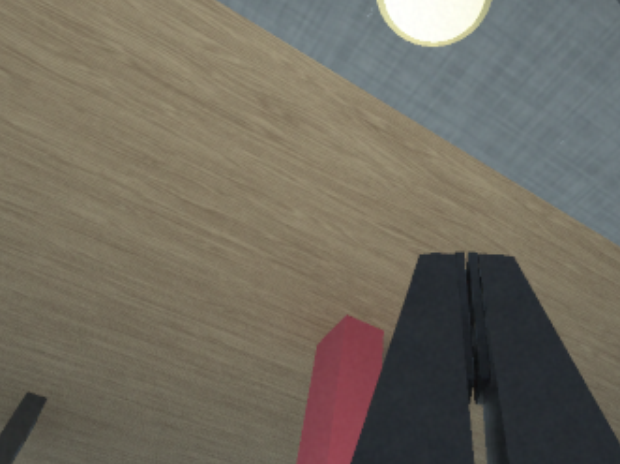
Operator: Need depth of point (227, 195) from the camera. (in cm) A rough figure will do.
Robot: 165 cm
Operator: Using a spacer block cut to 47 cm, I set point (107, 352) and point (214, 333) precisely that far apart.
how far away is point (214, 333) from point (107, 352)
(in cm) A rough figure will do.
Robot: 47 cm
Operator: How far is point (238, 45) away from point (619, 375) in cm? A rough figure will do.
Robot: 188 cm
